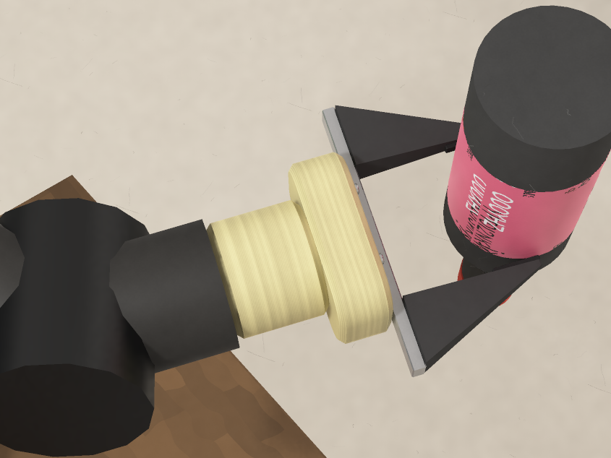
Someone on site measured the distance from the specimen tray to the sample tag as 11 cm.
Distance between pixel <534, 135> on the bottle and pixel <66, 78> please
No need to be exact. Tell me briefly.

Going straight from pixel <534, 135> on the bottle to pixel <66, 78> covers 183 cm.

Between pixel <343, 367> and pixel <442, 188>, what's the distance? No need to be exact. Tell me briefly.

A straight line from pixel <343, 367> to pixel <442, 188> would be 35 cm long.

